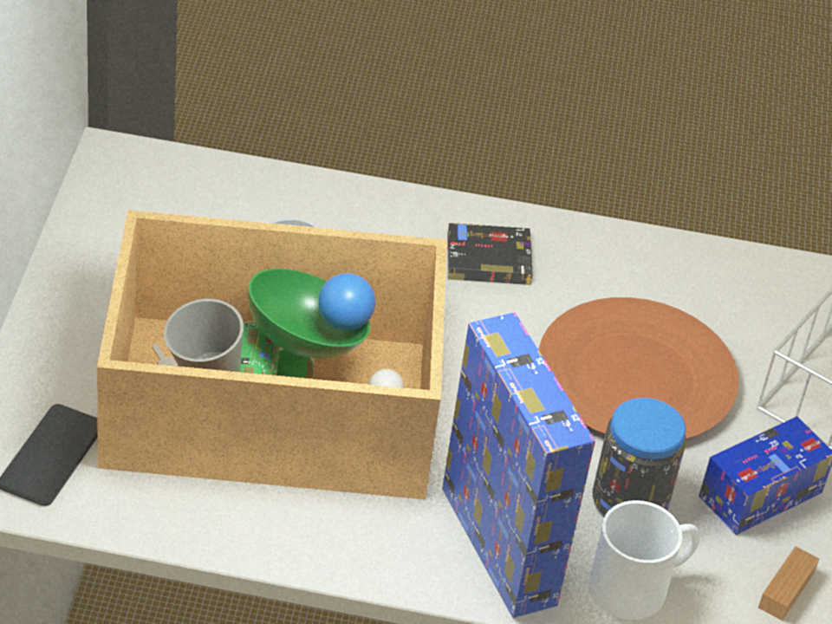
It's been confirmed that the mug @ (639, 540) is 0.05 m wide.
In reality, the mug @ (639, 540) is 0.05 m wide.
